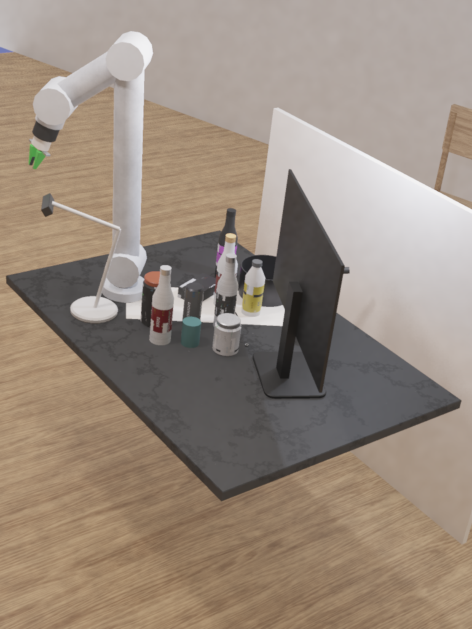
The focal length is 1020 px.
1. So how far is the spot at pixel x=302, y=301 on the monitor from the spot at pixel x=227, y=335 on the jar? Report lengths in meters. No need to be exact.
Looks like 0.3 metres.
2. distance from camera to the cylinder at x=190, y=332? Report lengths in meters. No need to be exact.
Estimated at 2.8 metres.
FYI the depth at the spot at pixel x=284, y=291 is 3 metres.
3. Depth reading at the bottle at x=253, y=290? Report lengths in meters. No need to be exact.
3.2 metres.
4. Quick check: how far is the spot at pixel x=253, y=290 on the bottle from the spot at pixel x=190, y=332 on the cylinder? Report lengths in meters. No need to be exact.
I get 0.3 metres.
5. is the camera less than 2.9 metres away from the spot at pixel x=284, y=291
no
